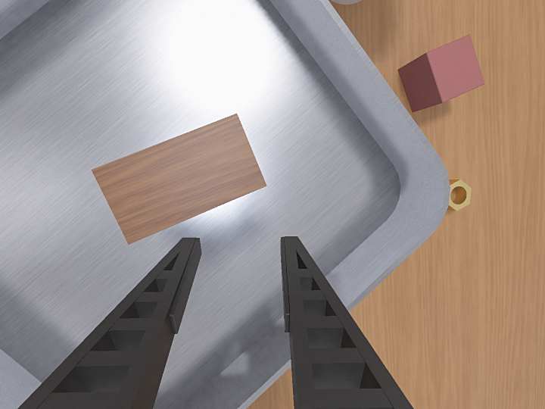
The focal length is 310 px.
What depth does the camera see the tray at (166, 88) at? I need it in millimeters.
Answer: Approximately 187 mm
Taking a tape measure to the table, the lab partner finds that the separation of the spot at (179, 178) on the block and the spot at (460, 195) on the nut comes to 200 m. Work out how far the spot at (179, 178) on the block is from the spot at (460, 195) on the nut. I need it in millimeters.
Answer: It looks closer to 195 mm, so I'd double-check that 200 m.
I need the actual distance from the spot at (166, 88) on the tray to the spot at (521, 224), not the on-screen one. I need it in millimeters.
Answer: Approximately 276 mm
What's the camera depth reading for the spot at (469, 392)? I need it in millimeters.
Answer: Approximately 248 mm
